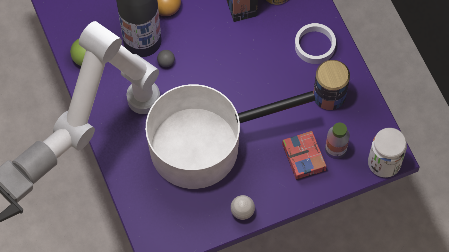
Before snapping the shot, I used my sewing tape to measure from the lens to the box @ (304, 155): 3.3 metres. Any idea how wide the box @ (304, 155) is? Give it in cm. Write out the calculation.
Distance from the camera ~ 330.0 cm (given)
Edge pixels: (288, 161), (319, 149)
Span in pixels = sqrt((319 - 288)**2 + (161 - 149)**2) = 33 px
Focal length ~ 1250 px
Actual span = distance from the camera * span in pixels / focal length = 330.0 * 33 / 1250 = 8.7 cm
